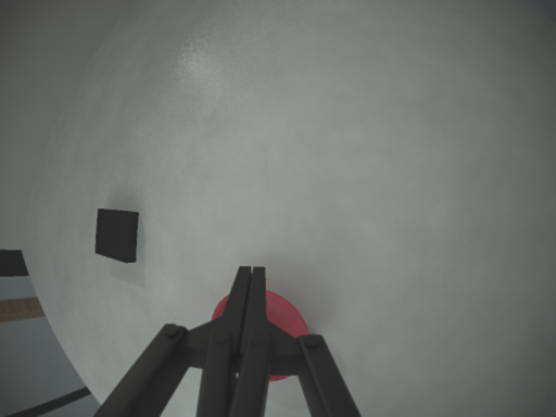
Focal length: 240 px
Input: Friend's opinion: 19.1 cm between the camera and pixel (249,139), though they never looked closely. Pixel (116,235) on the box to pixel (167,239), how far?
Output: 8.6 cm
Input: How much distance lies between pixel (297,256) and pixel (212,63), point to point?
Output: 28.4 cm
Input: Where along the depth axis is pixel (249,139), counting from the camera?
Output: 26.6 cm
